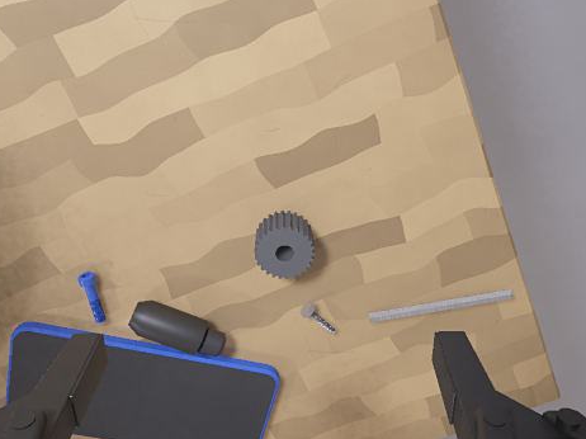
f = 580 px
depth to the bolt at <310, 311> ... 33 cm.
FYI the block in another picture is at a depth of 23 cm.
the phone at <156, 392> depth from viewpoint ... 36 cm.
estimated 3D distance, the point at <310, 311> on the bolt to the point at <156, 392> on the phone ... 11 cm.
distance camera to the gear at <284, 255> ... 31 cm.
